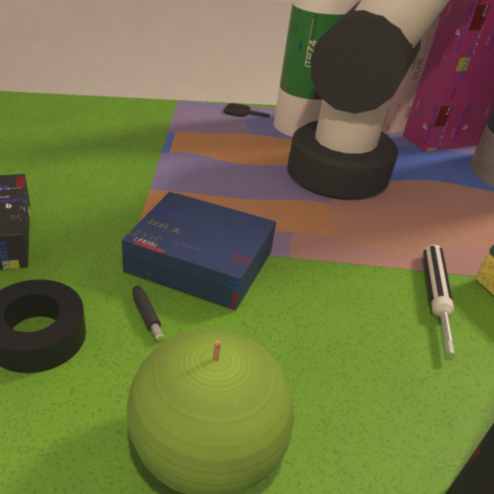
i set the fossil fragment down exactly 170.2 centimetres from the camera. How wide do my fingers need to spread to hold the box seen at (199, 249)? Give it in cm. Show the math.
Distance ≈ 37.0 cm
Endpoints: (136, 224), (261, 267)
Span in pixels = √((261 − 136)² + (267 − 224)²) = 132 px
Focal length ≈ 550 px
Real span = distance × span in pixels / focal length = 37.0 × 132 / 550 = 8.9 cm
